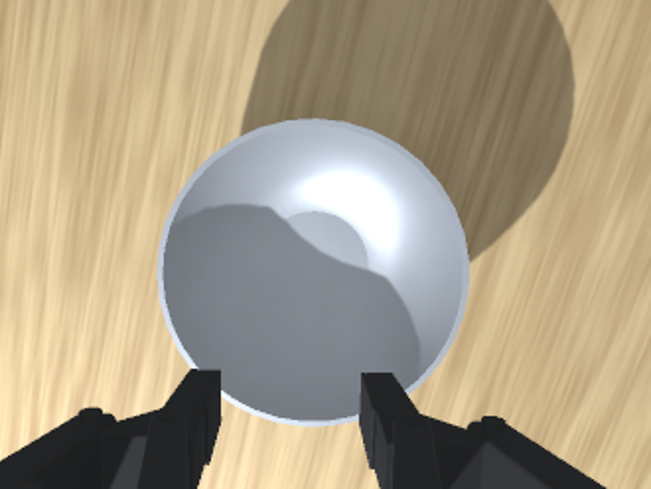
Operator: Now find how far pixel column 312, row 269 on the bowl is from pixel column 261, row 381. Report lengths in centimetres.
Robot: 7 centimeters
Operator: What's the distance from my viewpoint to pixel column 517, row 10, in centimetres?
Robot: 34.3 centimeters
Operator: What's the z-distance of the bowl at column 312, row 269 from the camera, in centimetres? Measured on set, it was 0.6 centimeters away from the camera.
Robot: 0.6 centimeters can't be right. It looks like about 35.7 centimeters.
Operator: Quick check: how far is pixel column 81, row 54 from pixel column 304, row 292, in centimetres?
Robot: 18 centimeters
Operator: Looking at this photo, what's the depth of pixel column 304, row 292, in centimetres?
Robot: 35.9 centimeters
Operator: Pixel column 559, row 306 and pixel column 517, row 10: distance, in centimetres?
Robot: 15.7 centimeters
